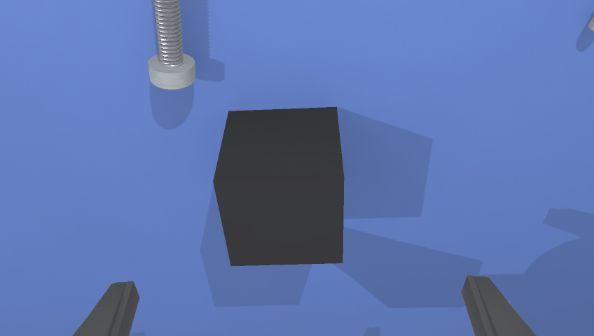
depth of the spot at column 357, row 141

5.6 inches

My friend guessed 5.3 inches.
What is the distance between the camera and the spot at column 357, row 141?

5.6 inches

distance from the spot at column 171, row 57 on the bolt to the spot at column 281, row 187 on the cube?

1.6 inches

